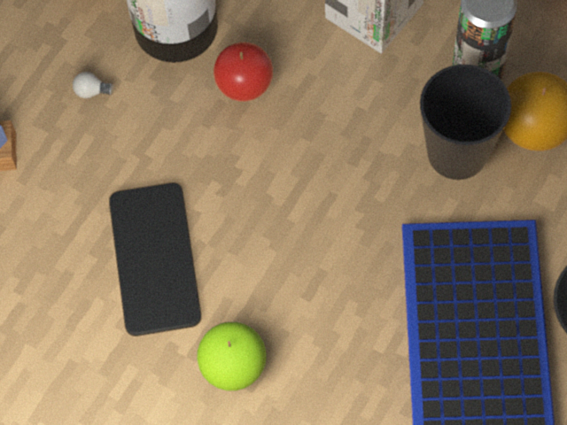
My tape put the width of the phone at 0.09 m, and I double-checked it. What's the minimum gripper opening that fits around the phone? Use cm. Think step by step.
Real size ≈ 9.0 cm, as given
There's nothing to calculate: the width is 9.0 cm.
